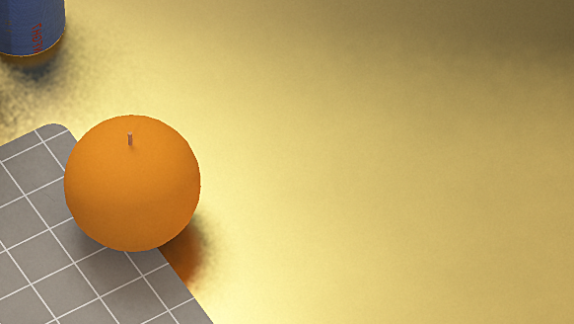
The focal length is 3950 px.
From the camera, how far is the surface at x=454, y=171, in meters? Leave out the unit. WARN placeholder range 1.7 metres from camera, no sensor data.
2.35

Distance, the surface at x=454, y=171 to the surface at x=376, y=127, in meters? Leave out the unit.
0.06

